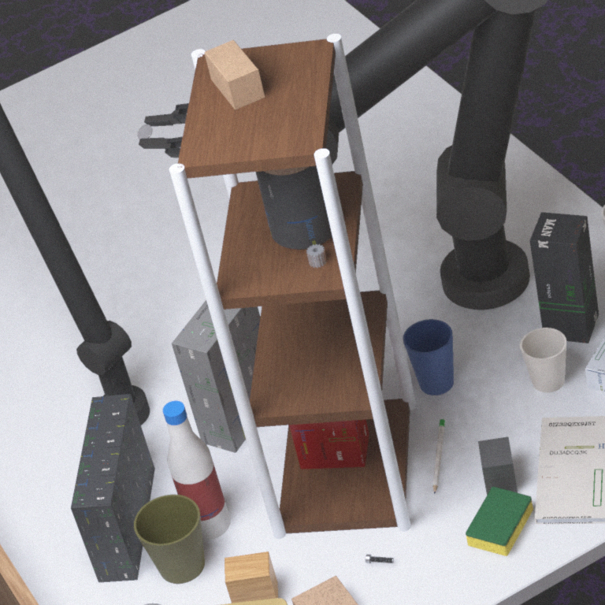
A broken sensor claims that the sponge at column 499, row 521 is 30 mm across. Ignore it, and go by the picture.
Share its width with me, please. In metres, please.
0.06 meters wide.
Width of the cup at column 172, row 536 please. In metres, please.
About 0.08 meters across.
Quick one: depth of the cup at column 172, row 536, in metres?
Its depth is about 2.86 meters.
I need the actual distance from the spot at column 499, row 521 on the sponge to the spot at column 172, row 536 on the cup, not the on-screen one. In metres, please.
0.45 meters
